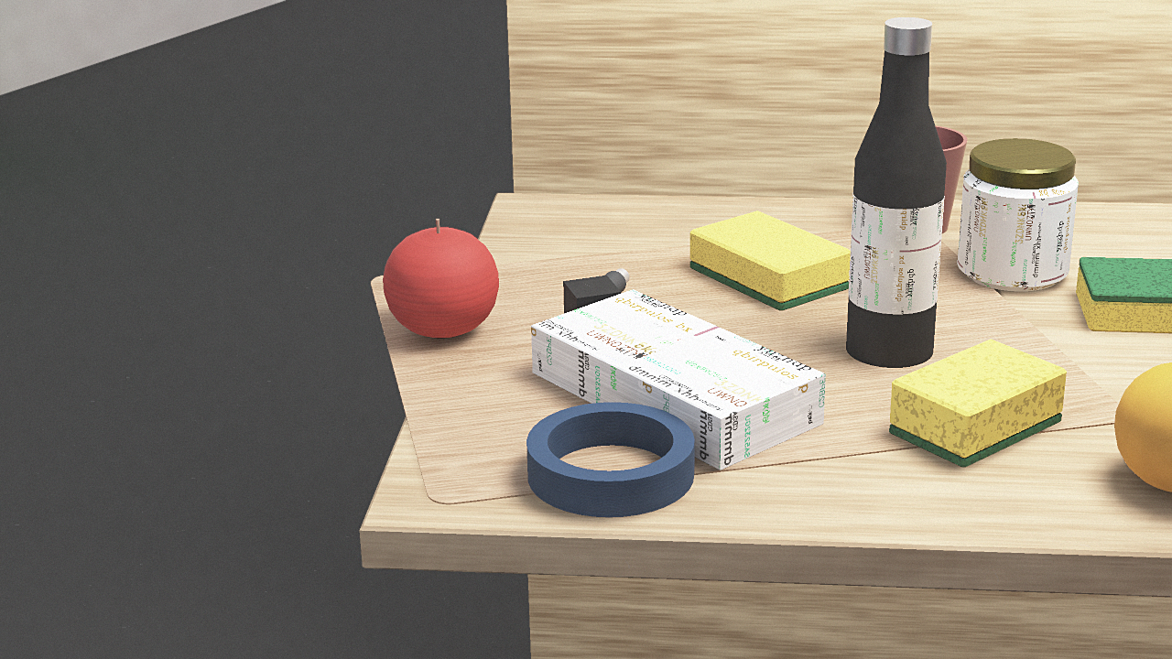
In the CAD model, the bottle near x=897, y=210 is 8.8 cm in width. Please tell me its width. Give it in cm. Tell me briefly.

The true width of the bottle near x=897, y=210 is 8.8 cm.

